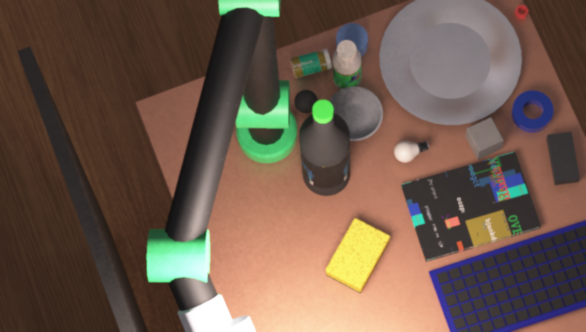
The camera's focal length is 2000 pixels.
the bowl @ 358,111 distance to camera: 3.19 metres
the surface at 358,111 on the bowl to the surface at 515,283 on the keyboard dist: 0.38 metres
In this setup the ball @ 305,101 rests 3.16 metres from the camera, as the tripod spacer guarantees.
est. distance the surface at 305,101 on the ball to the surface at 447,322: 0.42 metres
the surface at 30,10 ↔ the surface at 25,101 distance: 0.19 metres
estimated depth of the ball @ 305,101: 3.16 metres
